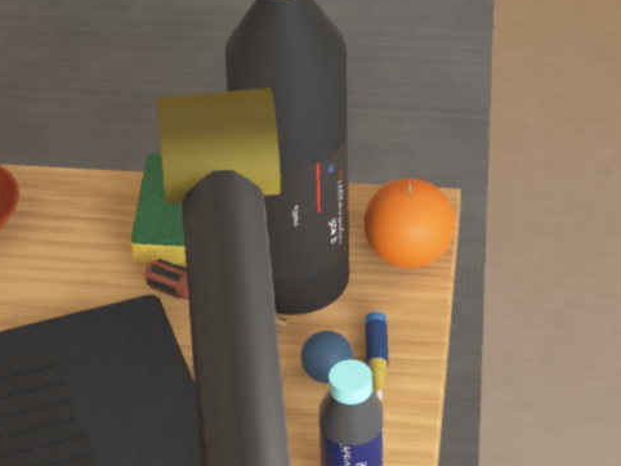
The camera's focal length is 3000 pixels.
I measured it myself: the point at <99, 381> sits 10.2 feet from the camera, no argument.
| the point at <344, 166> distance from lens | 10.2 feet |
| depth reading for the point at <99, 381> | 10.2 feet |
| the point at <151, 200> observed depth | 10.7 feet |
